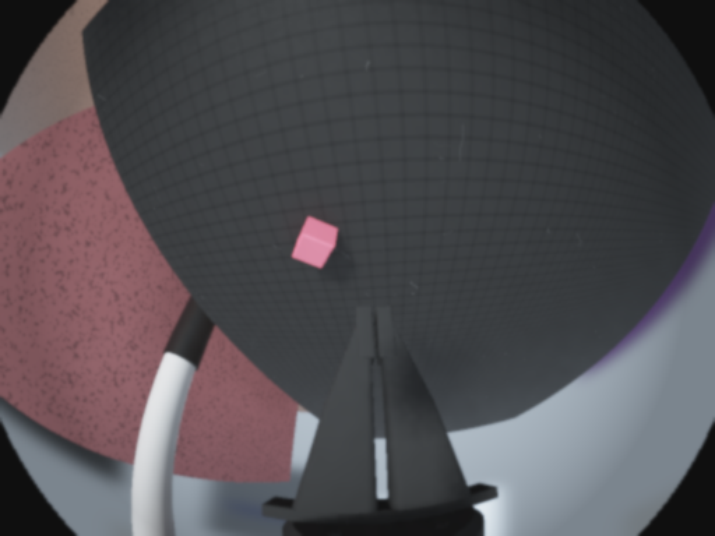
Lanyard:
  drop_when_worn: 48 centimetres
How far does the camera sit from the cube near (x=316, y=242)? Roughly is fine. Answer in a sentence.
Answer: The cube near (x=316, y=242) sits 17 centimetres from the camera.
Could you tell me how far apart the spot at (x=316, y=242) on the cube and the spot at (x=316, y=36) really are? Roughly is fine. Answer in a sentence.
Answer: A straight line from the spot at (x=316, y=242) on the cube to the spot at (x=316, y=36) would be 14 centimetres long.
